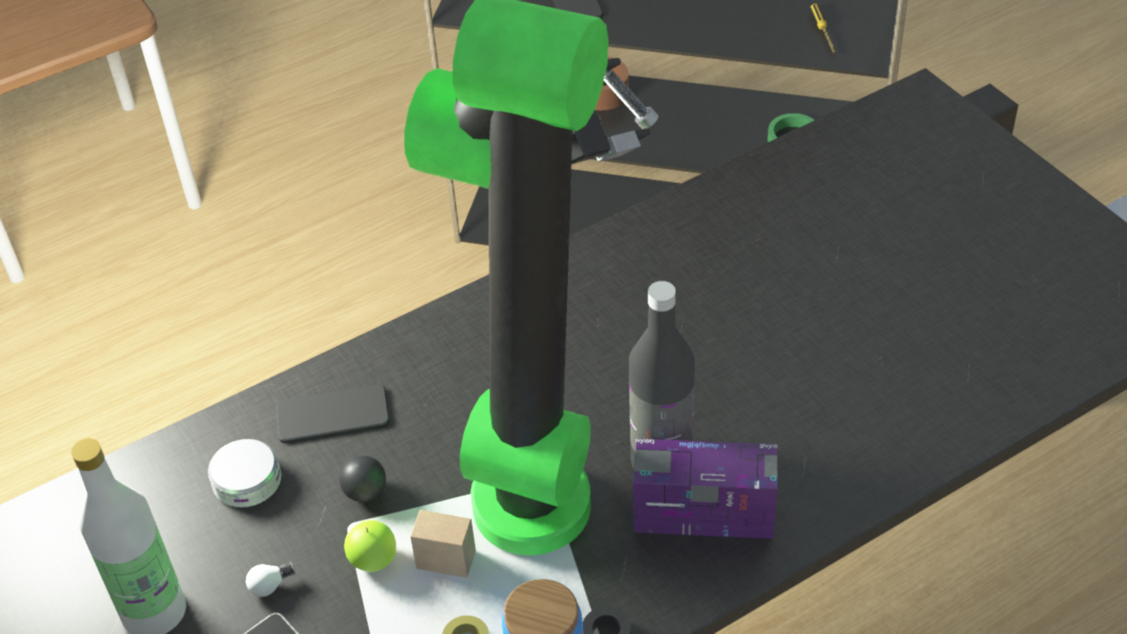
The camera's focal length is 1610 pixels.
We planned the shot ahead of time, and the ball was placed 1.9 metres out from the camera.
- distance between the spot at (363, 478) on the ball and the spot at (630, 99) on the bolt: 0.5 metres
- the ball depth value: 1.9 metres
